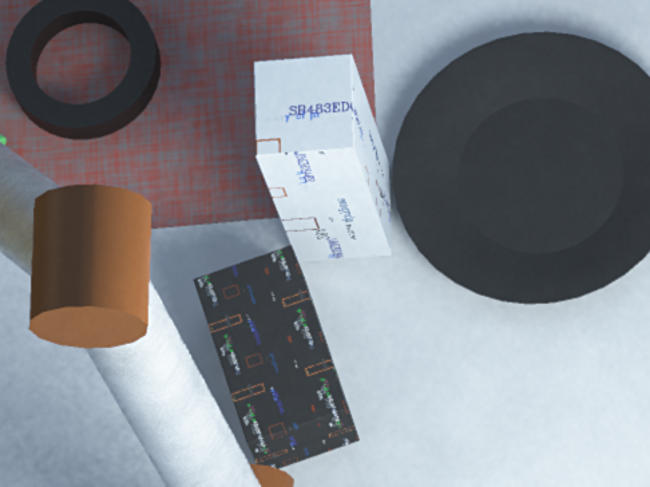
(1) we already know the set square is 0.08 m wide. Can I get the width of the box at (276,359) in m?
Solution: 0.08
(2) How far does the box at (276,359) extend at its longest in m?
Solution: 0.15
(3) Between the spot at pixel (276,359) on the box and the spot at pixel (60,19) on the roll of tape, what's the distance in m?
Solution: 0.35
